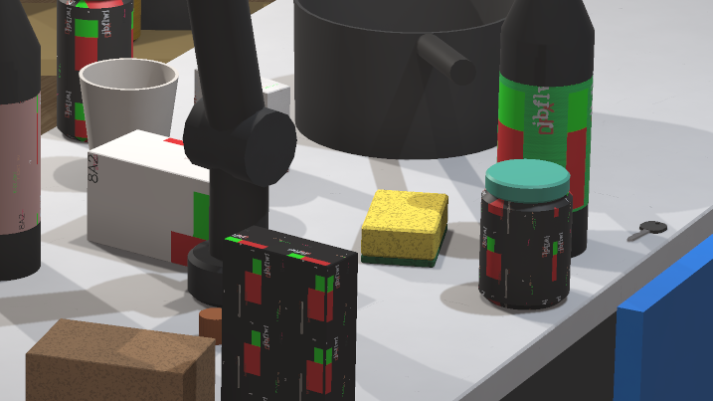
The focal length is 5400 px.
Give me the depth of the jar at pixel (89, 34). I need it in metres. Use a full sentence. The distance from the camera to the jar at pixel (89, 34) is 4.62 metres.
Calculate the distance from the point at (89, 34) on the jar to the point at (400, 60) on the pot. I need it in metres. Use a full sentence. A string stretched from the point at (89, 34) on the jar to the point at (400, 60) on the pot would measure 0.27 metres.
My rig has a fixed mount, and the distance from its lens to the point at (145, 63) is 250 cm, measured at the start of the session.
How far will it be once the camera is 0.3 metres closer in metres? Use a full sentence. Going by the figure you gave, it's 2.2 metres.
